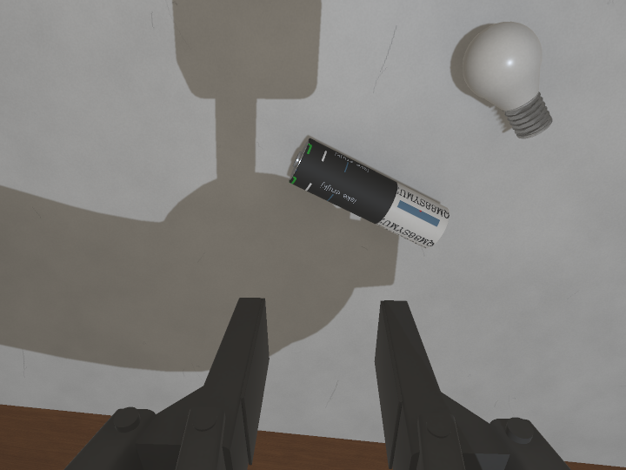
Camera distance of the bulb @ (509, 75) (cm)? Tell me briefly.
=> Estimated at 14.3 cm.
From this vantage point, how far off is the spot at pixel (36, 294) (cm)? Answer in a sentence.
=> That's 23.4 cm.
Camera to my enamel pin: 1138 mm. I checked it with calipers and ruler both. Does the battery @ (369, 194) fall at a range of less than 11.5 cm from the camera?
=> No.
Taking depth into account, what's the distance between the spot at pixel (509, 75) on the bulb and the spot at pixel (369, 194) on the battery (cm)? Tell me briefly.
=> Looks like 6.6 cm.
